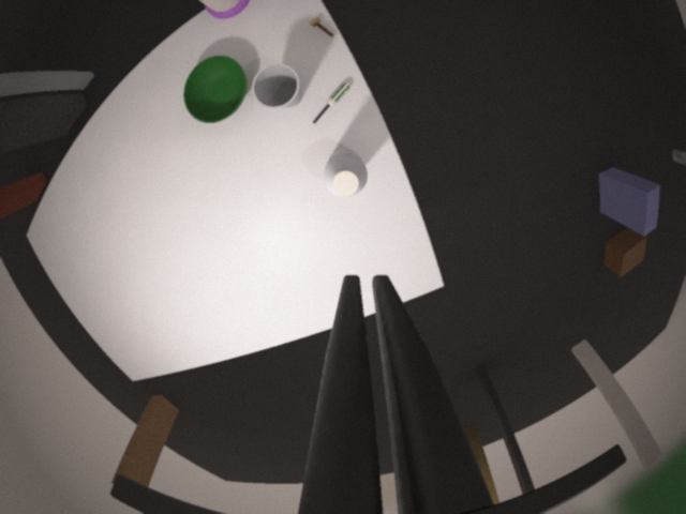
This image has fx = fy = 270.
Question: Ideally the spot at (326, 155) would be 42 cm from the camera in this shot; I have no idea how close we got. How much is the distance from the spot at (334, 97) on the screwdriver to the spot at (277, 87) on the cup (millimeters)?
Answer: ~103 millimeters

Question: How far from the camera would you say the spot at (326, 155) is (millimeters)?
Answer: ~470 millimeters

